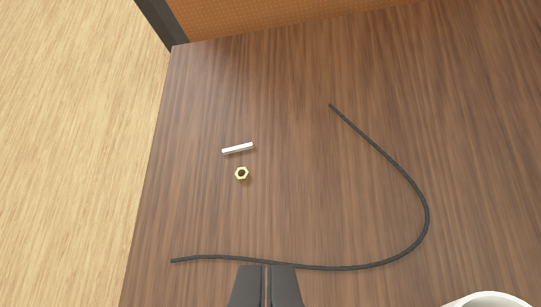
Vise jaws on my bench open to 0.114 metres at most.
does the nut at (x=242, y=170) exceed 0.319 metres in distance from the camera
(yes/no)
yes

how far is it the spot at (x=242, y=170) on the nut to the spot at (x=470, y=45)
Roughly 0.342 metres in a straight line.

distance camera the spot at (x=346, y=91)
Looks like 0.466 metres.

